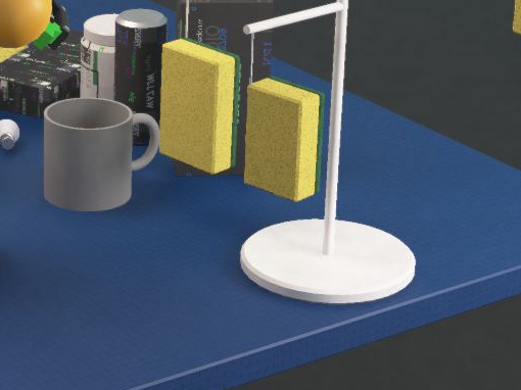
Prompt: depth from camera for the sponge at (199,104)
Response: ~1.92 metres

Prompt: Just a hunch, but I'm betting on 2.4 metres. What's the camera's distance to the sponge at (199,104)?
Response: ~1.92 metres

